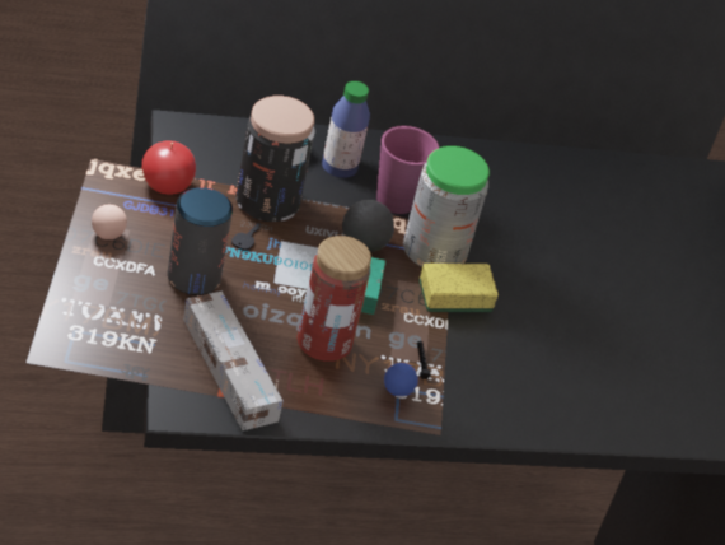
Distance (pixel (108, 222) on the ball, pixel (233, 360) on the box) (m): 0.3
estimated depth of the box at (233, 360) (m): 1.9
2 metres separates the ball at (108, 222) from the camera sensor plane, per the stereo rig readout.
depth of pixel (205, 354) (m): 1.9
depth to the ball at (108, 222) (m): 2
